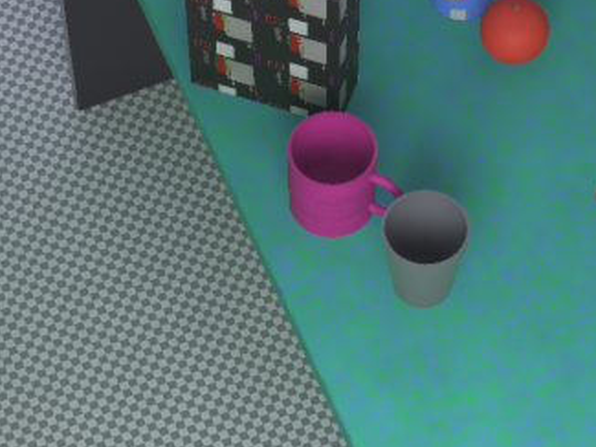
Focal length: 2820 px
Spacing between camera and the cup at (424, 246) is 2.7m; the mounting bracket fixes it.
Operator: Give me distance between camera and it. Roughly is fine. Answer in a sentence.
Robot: The depth is 2.7m.
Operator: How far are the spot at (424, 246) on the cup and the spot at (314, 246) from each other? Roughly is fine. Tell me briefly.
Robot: 0.1m
